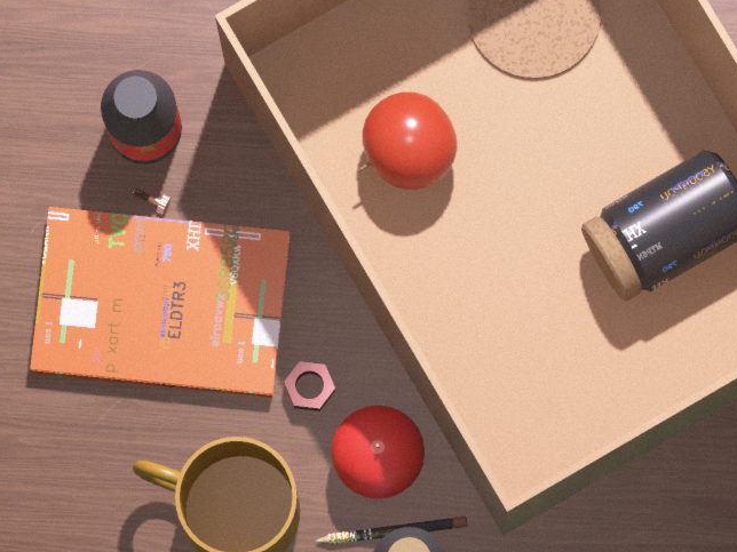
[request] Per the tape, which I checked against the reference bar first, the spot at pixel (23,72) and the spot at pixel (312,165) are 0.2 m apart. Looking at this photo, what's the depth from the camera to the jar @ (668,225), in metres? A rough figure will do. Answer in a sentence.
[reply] It's 3.1 m away.
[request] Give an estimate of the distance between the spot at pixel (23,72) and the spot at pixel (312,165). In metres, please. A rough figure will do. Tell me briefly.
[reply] 0.2 m, as you mentioned.
